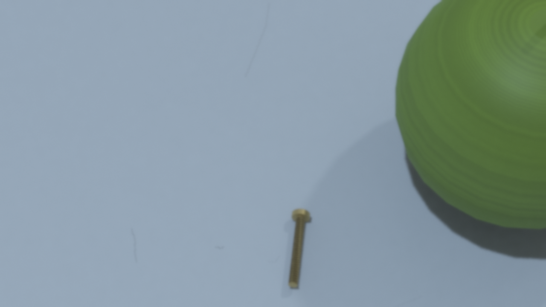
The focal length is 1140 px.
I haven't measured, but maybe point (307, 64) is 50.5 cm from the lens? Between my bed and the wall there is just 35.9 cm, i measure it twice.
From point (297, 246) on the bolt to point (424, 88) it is 6.5 cm.
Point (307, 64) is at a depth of 38.7 cm.
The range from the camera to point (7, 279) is 34.5 cm.
